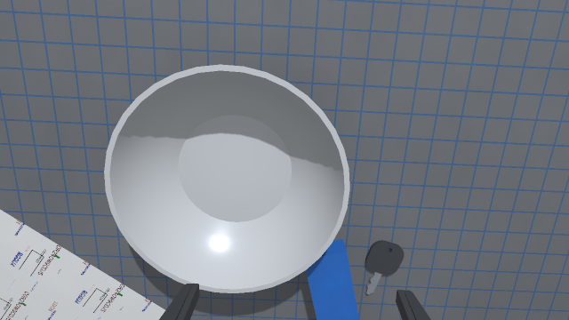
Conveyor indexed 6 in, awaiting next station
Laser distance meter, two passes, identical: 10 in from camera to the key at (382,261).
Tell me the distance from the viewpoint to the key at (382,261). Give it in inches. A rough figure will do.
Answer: 10
